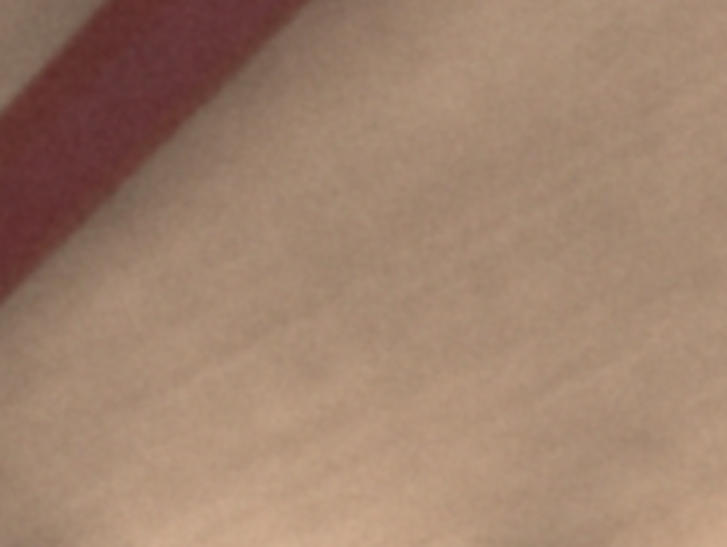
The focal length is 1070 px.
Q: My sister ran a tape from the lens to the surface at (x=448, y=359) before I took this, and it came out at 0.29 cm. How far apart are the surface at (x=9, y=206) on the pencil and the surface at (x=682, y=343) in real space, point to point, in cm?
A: 5.6 cm.
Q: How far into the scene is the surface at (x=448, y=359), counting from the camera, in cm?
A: That 0.29 cm doesn't fit this picture. I'd estimate 8.8 cm.
